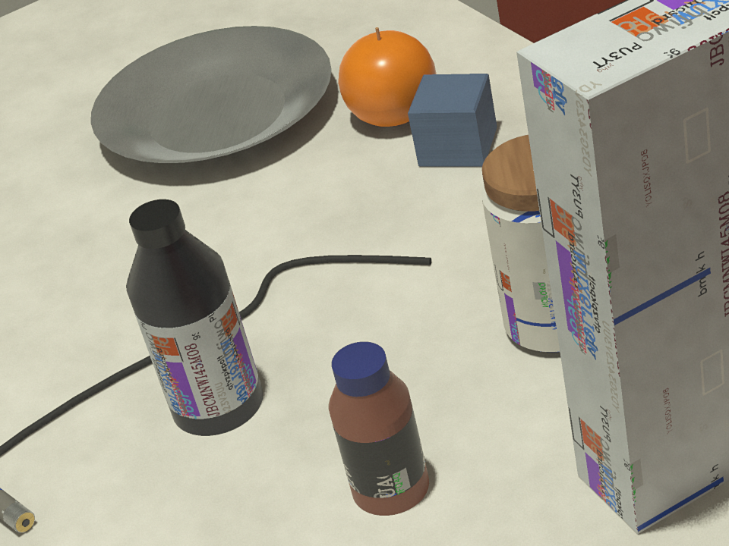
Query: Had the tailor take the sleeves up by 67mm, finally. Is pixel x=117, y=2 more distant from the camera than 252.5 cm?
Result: No
